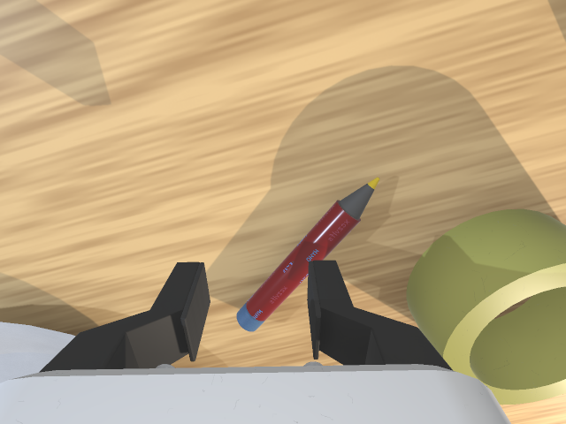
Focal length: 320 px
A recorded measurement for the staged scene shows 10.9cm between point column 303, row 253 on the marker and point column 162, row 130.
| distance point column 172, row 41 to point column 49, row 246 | 15.3cm |
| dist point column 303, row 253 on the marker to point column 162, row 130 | 10.9cm |
